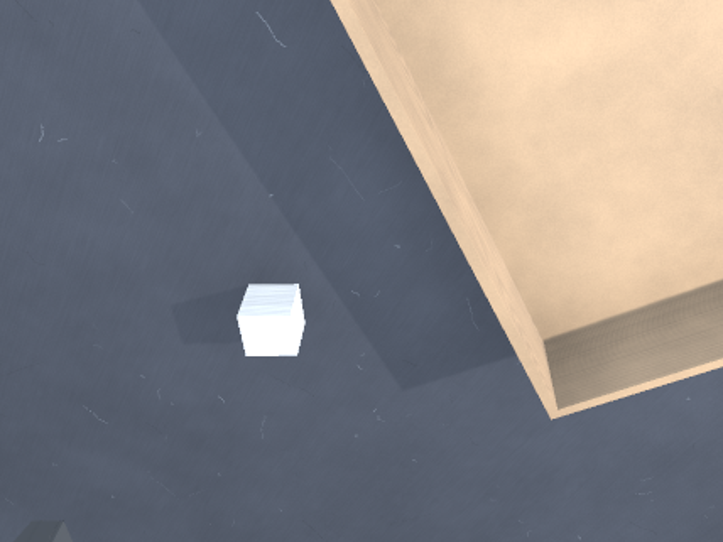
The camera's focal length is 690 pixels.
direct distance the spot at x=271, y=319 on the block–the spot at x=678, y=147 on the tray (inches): 7
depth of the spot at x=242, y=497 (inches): 16
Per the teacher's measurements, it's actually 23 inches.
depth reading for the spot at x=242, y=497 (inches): 23
